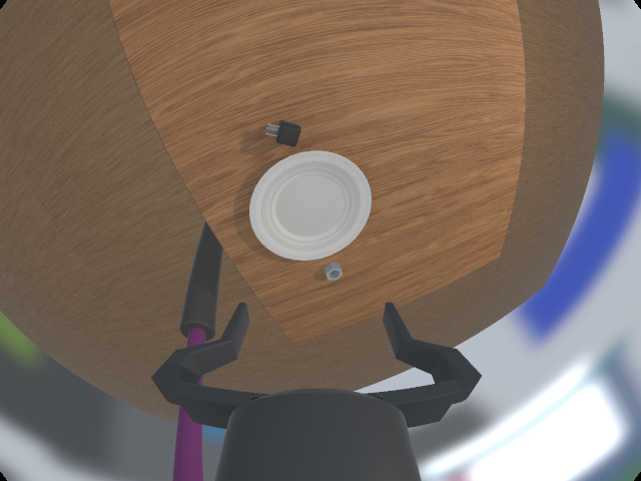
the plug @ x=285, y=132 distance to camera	0.293 meters
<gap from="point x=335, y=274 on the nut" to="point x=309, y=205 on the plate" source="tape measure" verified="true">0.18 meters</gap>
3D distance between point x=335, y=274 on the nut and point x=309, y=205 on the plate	0.18 meters
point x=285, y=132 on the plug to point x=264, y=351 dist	2.618 meters
